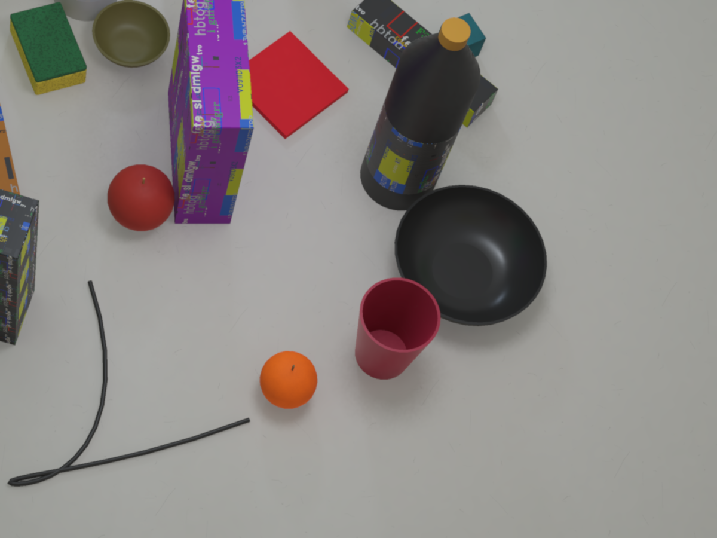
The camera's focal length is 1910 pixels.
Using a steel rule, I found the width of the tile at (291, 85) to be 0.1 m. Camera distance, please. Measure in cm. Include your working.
True span = 10.0 cm (from the question)
Edge pixels: (258, 54), (317, 114)
Apparent span = sqrt((317 - 258)^2 + (114 - 54)^2) = 84 px
Depth = focal length * true span / apparent span = 1910 * 10.0 / 84 = 227.4 cm
